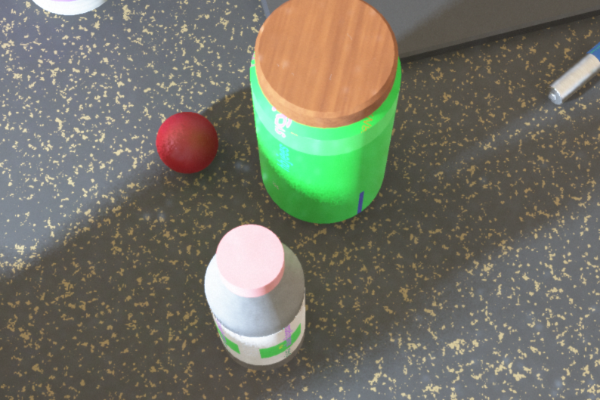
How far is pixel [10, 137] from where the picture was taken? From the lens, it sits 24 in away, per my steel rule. 24 in.
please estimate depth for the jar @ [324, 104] ~18.1 in.
